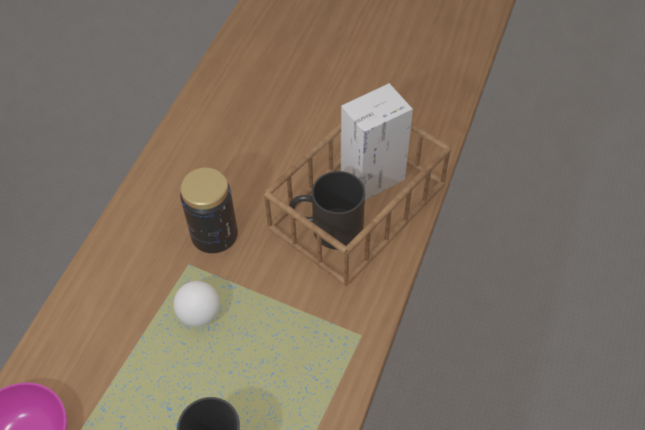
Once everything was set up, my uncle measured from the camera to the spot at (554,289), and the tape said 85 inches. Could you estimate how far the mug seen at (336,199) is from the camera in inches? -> About 51.4 inches
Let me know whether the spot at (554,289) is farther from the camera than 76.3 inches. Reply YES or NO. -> YES
